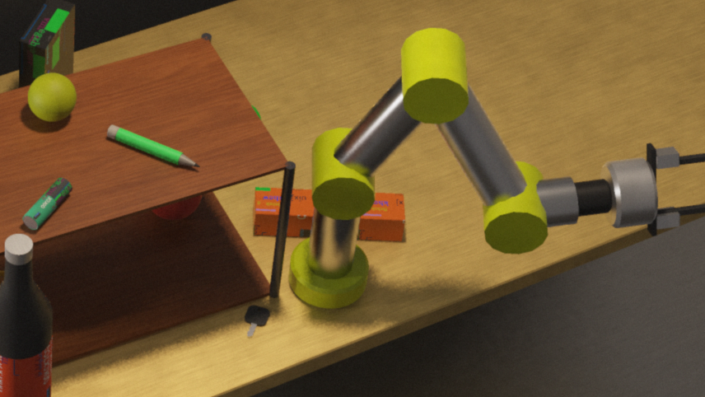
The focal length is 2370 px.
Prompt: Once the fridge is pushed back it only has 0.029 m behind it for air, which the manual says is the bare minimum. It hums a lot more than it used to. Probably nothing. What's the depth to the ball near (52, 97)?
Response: About 2.72 m

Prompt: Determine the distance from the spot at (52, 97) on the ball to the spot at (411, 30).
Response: About 0.71 m

